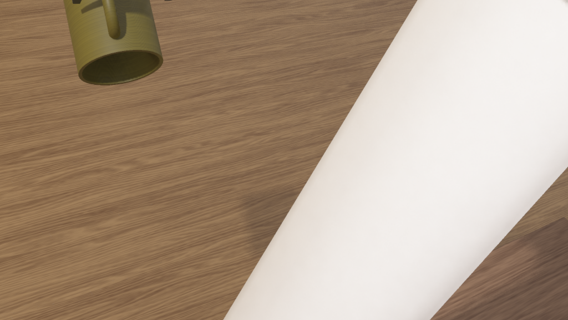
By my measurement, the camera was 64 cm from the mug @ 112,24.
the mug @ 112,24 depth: 64 cm
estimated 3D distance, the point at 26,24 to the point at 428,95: 195.5 cm
